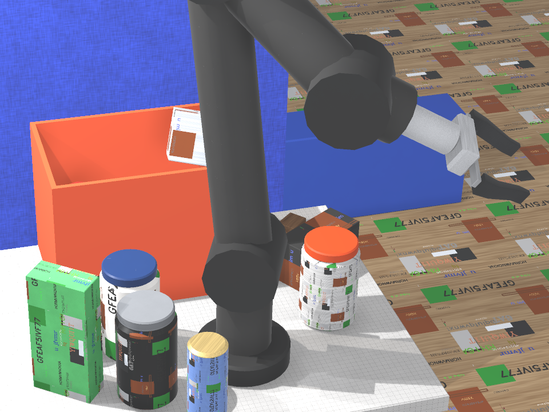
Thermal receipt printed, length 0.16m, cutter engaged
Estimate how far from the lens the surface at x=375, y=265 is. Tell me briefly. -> 3.73m, roughly.
